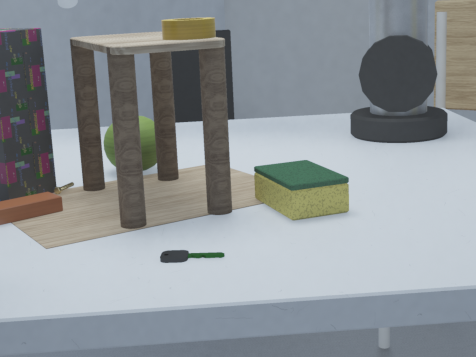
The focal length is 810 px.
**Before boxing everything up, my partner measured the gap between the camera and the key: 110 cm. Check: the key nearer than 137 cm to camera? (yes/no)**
Yes.

